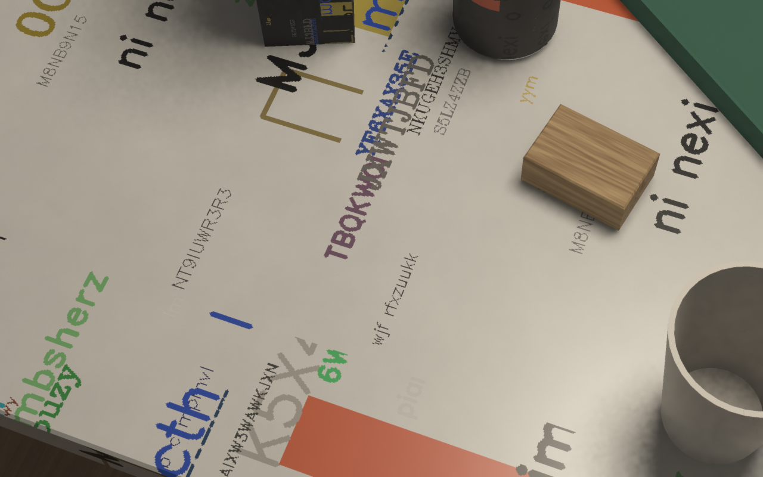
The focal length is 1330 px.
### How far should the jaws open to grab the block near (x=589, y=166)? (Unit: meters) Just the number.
0.068

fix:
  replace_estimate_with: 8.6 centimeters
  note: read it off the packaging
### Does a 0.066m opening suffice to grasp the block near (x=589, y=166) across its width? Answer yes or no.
no

